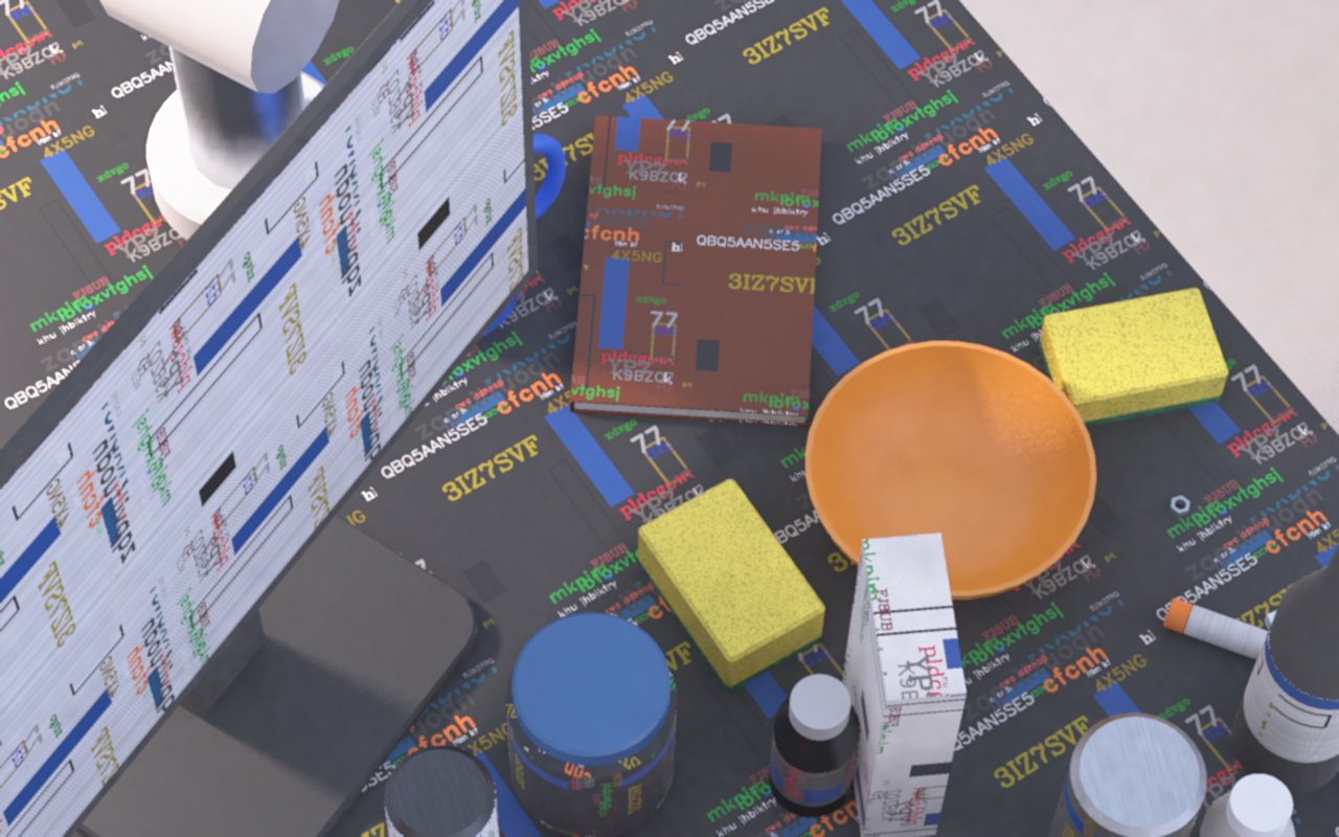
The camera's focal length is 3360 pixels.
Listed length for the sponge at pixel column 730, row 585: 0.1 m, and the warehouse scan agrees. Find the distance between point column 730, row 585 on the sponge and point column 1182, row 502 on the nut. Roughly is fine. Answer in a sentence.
Going straight from point column 730, row 585 on the sponge to point column 1182, row 502 on the nut covers 0.3 m.
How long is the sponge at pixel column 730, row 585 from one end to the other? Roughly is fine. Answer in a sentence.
The true length of the sponge at pixel column 730, row 585, not its pixel size, is 0.1 m.
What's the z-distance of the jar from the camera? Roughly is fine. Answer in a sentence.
The jar has a depth from the camera of 1.7 m.
